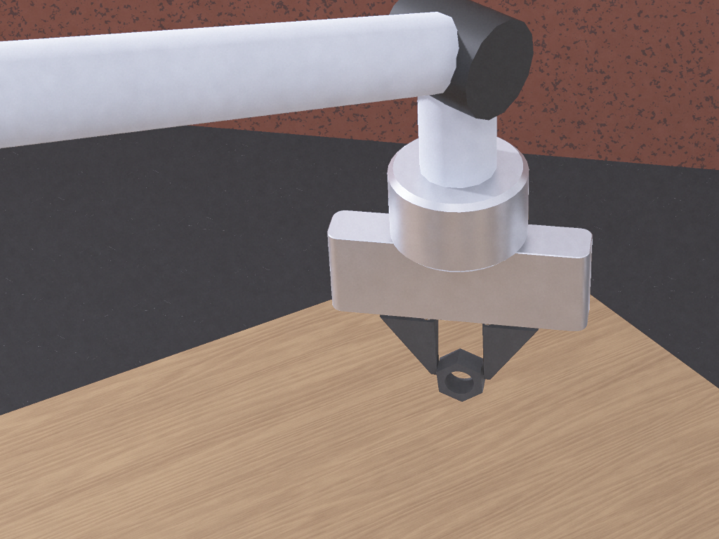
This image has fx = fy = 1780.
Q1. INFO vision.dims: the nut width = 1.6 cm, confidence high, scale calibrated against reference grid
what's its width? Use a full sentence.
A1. Measured across, the nut comes to 1.6 cm.

